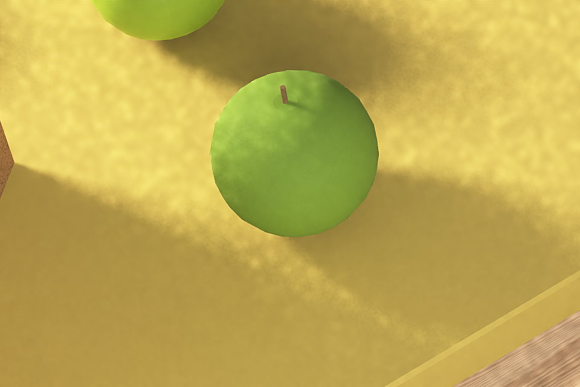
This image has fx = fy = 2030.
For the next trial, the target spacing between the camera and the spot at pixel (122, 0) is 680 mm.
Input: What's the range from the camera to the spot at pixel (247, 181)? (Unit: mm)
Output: 935 mm
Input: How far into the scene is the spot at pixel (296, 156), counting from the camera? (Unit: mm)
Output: 927 mm
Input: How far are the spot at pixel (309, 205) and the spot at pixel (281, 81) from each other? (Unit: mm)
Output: 61 mm
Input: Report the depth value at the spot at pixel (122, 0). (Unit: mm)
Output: 1030 mm
